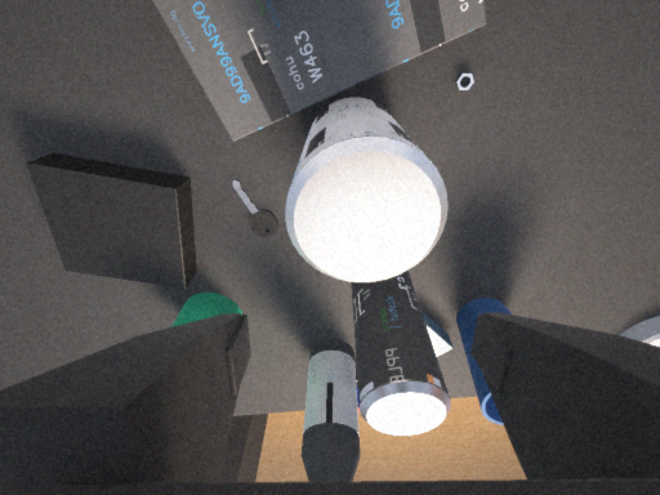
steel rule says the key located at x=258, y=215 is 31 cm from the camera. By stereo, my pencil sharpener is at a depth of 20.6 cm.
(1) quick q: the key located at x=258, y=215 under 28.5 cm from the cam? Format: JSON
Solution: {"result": false}
